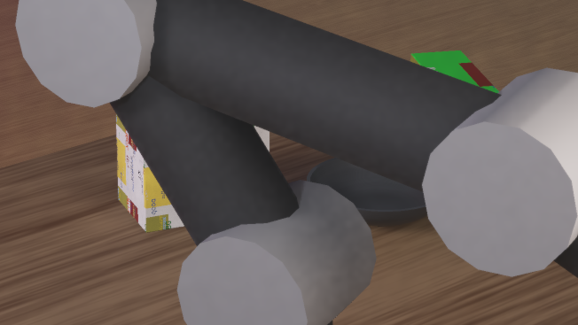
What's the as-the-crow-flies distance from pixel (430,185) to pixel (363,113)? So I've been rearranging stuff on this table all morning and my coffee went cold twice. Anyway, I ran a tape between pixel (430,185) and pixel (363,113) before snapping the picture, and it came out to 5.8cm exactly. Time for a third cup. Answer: The 3D distance between pixel (430,185) and pixel (363,113) comes to 5.8cm.
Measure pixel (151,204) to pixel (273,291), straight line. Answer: Between pixel (151,204) and pixel (273,291), the distance is 36.6cm.
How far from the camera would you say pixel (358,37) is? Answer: The camera sees pixel (358,37) at a depth of 427.2cm.
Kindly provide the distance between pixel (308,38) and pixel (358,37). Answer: The distance from pixel (308,38) to pixel (358,37) is 327cm.
